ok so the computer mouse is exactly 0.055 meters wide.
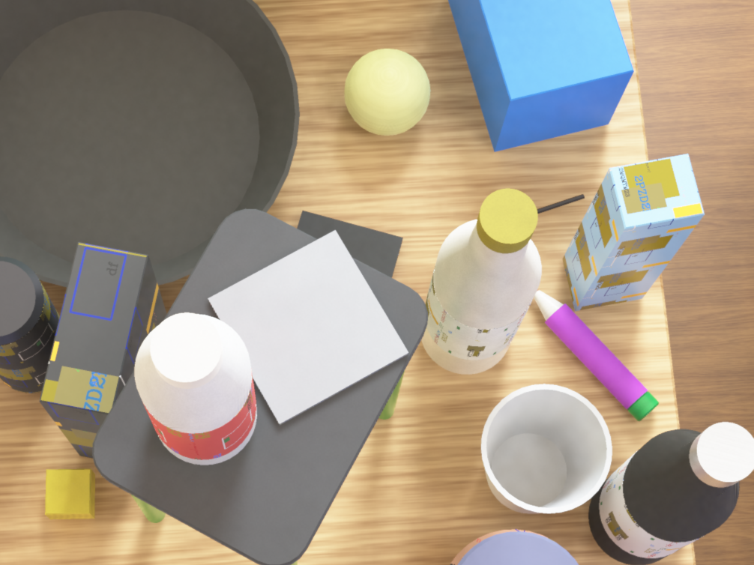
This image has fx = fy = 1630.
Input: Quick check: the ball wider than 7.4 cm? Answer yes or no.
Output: No
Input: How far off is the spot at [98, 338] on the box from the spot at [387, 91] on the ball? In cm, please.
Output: It comes to 27.7 cm.
